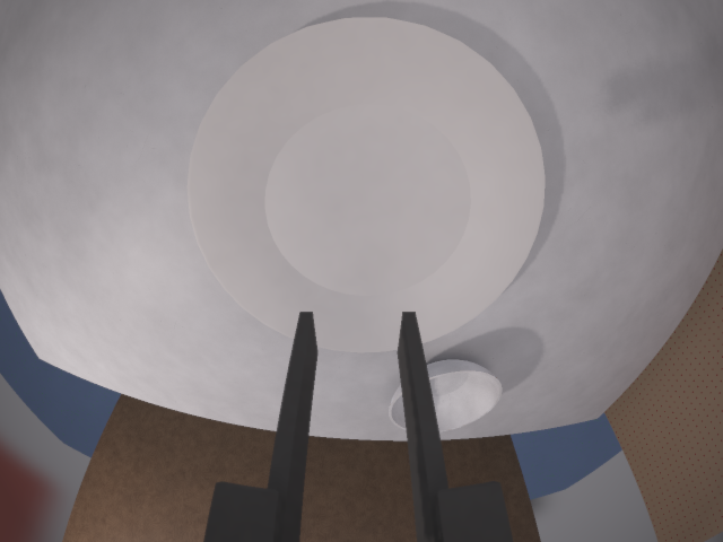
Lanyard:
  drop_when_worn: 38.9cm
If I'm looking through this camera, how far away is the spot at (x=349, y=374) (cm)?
The spot at (x=349, y=374) is at a depth of 32.6cm.

